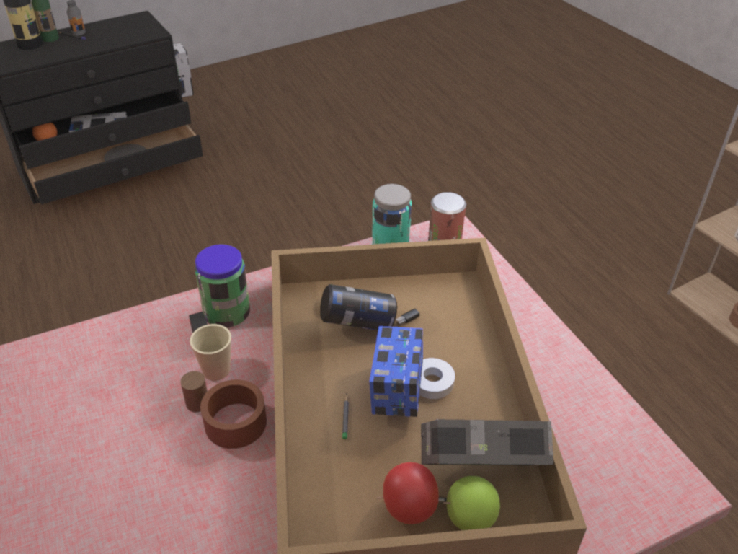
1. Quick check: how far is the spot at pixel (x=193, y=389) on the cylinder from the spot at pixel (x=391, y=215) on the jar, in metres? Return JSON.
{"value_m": 0.483}
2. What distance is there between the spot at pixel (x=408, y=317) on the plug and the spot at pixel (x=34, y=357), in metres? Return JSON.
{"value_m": 0.645}
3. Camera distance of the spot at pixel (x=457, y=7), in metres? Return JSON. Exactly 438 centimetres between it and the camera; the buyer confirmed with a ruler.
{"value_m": 4.38}
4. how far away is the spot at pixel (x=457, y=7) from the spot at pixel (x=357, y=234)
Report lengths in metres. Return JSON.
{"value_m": 2.141}
